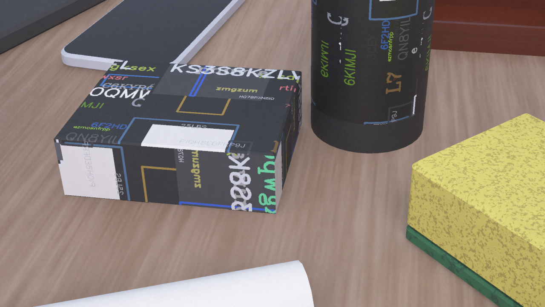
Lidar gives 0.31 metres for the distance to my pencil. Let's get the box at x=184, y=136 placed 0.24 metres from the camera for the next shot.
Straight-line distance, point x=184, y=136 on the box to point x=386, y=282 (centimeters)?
9.7

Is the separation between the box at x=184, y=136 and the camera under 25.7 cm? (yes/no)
no

